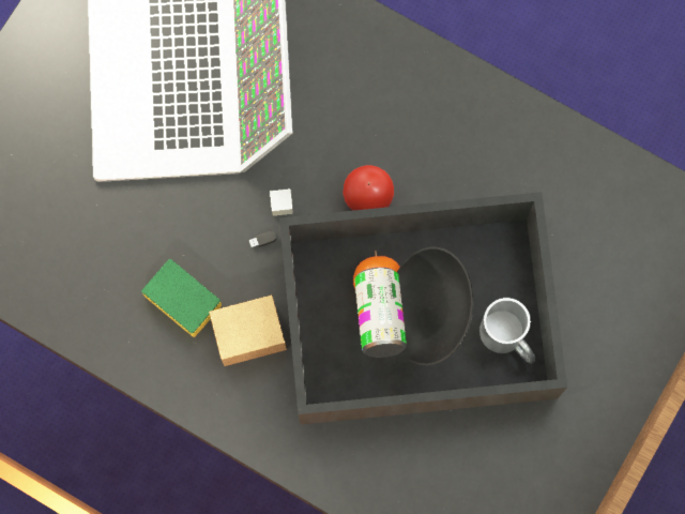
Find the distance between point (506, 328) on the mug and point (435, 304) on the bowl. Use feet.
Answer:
0.5 ft
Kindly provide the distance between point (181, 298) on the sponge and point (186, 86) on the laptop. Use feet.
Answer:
1.2 ft
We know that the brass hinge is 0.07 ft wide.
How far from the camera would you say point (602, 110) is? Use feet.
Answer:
12 ft
